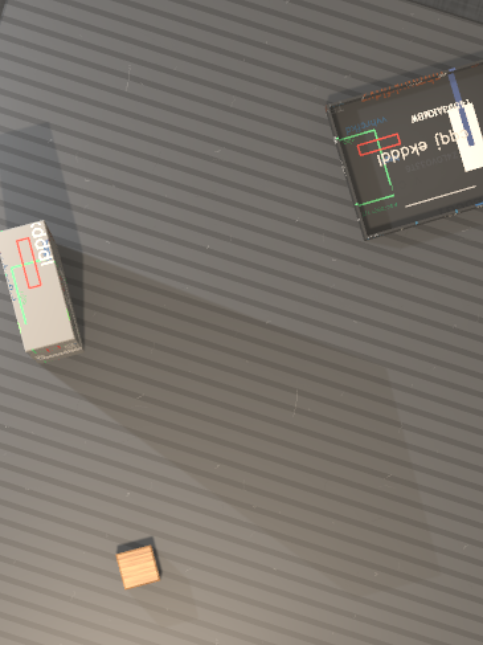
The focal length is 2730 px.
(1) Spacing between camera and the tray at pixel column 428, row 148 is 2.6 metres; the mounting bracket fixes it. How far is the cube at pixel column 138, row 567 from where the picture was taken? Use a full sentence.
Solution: The distance between the lens and the cube at pixel column 138, row 567 is 2.54 metres.
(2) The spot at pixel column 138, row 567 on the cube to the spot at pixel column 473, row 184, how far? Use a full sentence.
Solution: Between the spot at pixel column 138, row 567 on the cube and the spot at pixel column 473, row 184, the distance is 0.48 metres.
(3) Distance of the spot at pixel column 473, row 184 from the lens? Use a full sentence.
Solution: The spot at pixel column 473, row 184 is at a depth of 2.6 metres.
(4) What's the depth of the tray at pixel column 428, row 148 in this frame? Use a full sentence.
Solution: Relative to the camera, the tray at pixel column 428, row 148 sits at a depth of 2.6 metres.
